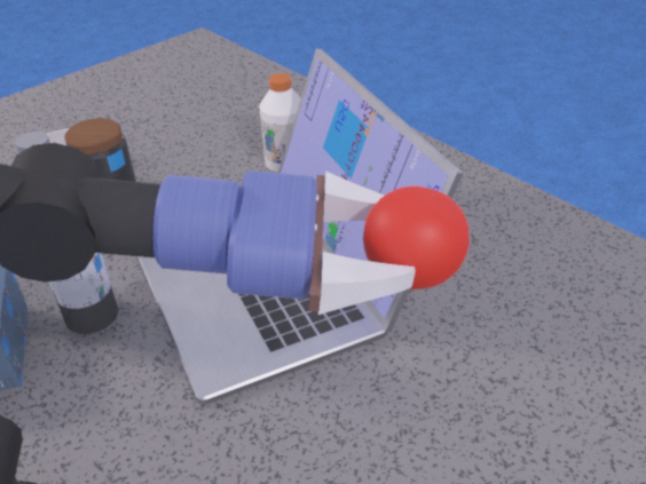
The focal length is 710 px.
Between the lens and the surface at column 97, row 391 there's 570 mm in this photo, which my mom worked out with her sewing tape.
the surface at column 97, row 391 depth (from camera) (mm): 570
